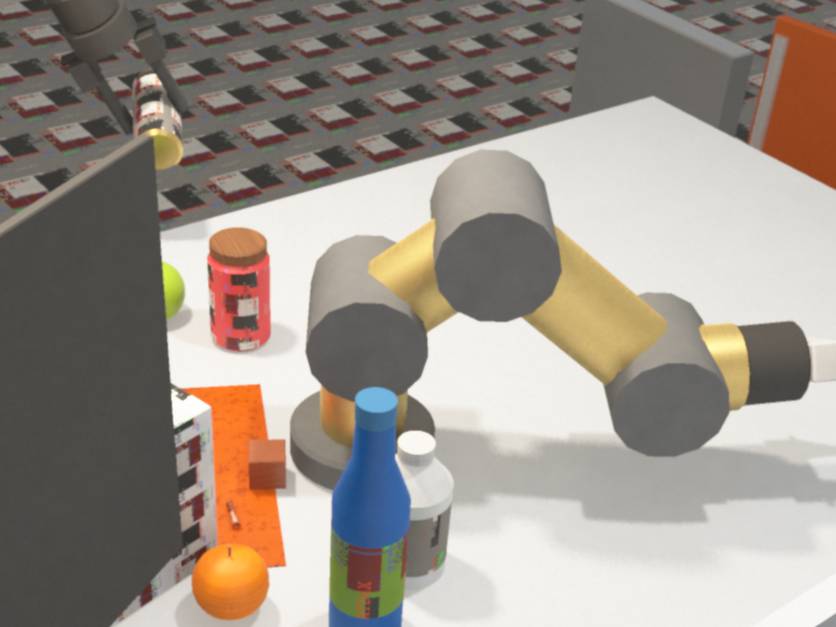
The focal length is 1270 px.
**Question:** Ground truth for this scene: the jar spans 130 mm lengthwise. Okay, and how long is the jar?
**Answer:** 130 mm

